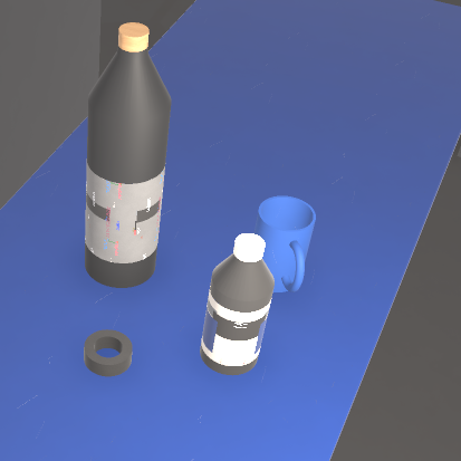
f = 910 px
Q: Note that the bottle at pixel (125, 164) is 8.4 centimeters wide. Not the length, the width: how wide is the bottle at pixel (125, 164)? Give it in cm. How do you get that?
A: Physical size ≈ 8.4 cm (as stated)
No estimate is needed, so the answer is 8.4 cm.
